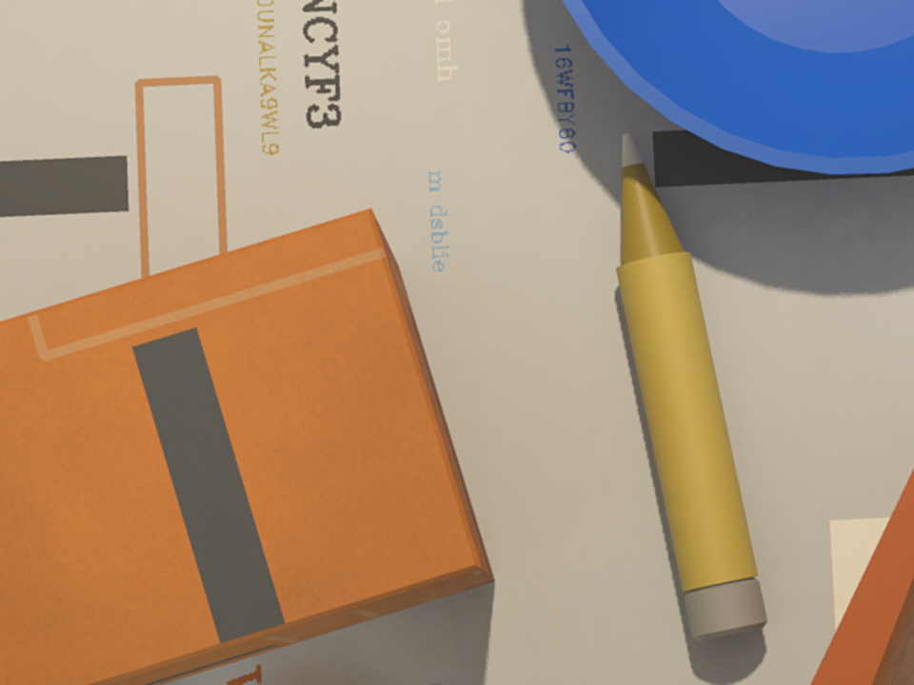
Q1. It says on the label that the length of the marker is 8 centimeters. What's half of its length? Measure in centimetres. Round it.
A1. 4 centimeters

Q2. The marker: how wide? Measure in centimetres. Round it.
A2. 1 centimeter

